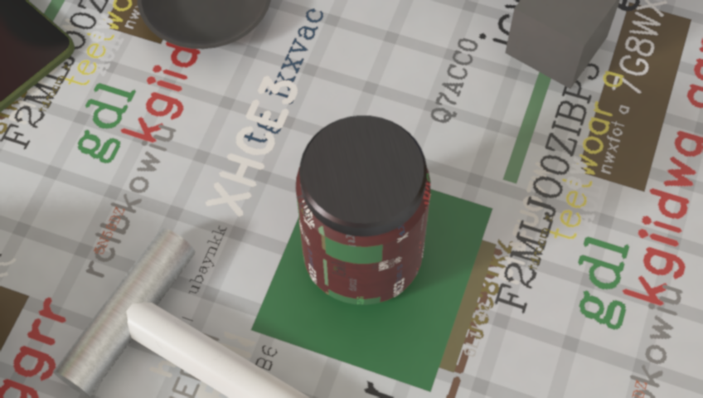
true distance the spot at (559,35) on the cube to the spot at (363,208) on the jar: 214 mm.
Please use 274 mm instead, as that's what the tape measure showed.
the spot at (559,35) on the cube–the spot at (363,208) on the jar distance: 274 mm.
